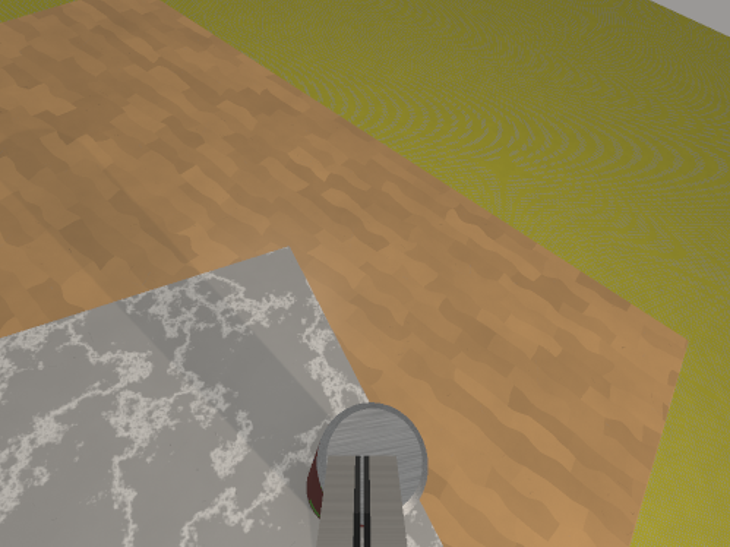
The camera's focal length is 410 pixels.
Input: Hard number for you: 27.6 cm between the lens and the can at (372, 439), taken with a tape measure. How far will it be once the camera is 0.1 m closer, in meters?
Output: 0.176 m
